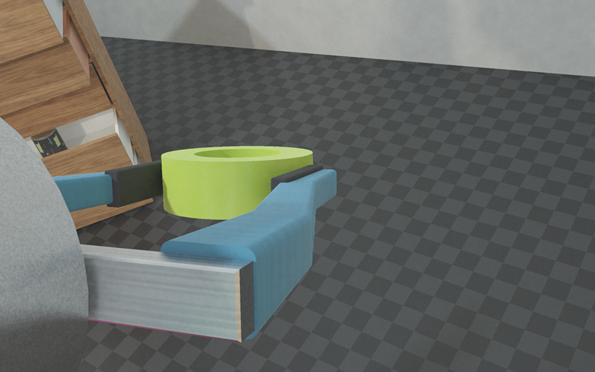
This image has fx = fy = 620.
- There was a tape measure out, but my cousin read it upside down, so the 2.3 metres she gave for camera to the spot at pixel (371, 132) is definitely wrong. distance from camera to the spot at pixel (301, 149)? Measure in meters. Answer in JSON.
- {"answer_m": 0.234}
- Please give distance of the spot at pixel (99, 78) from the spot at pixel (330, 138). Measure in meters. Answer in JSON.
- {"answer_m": 0.697}
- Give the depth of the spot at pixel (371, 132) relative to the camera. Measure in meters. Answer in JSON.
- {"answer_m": 1.888}
